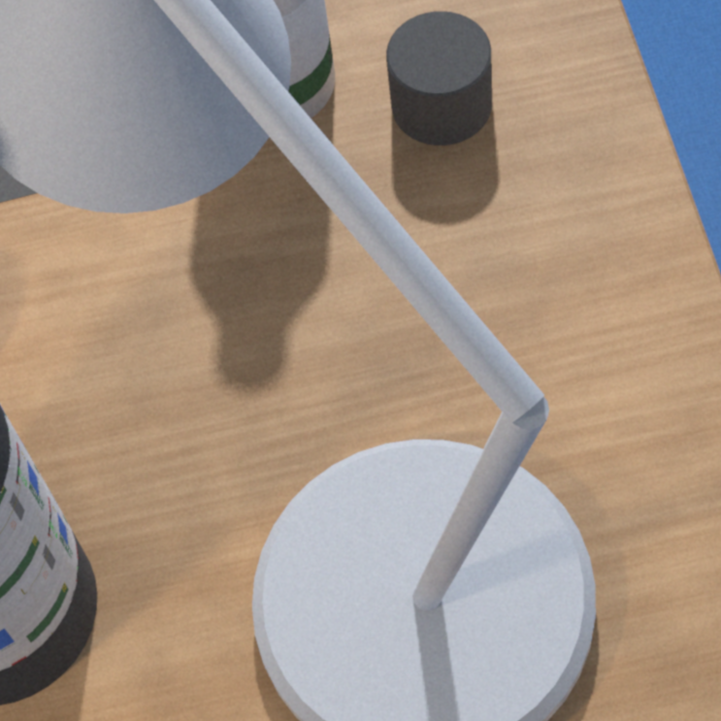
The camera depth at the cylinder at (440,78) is 851 mm.
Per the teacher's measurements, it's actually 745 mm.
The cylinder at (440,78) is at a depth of 745 mm.
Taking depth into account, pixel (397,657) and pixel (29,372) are 197 mm apart.
